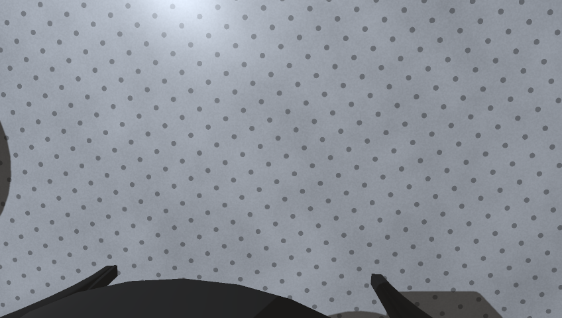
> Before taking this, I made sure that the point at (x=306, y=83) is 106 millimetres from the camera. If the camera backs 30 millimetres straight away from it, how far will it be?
136 millimetres
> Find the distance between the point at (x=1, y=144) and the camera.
113 millimetres
